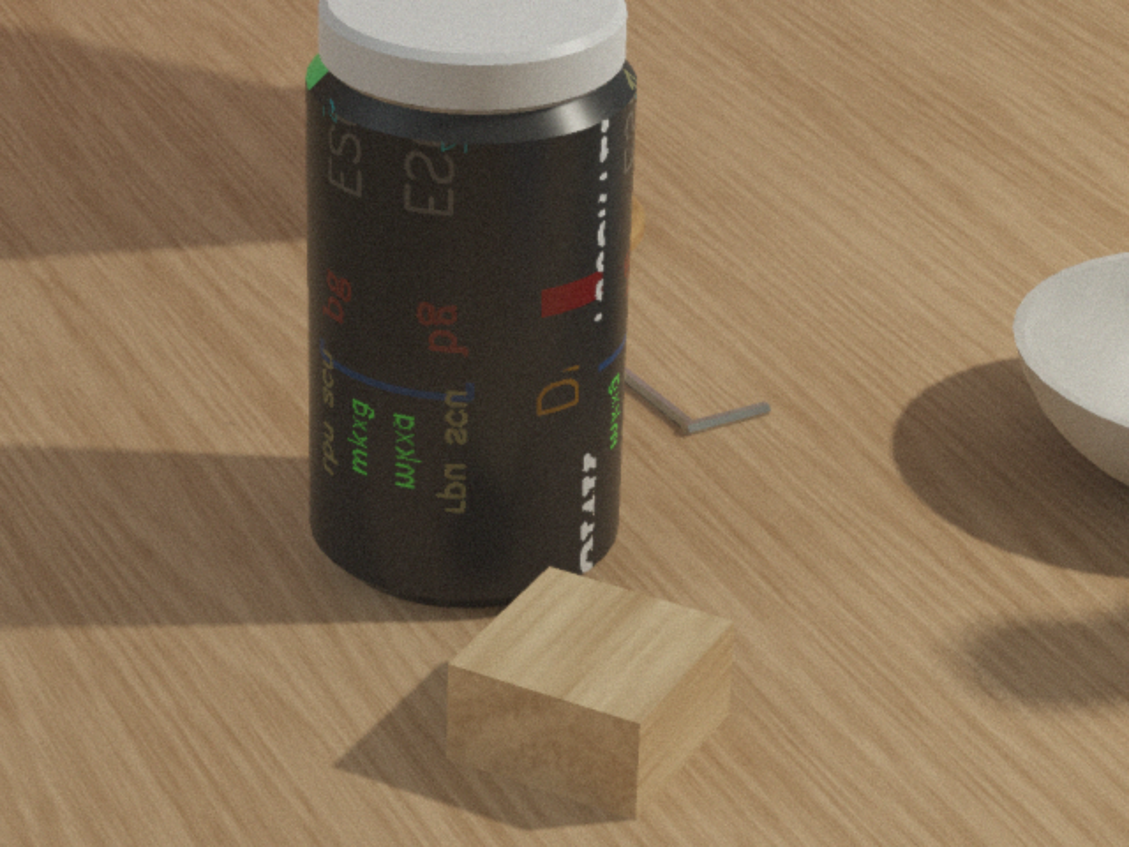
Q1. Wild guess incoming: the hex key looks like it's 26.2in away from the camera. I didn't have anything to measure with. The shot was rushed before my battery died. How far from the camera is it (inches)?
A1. 35.5

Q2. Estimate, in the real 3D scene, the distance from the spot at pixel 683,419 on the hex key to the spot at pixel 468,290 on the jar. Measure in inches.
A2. 5.7

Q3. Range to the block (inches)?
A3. 29.1

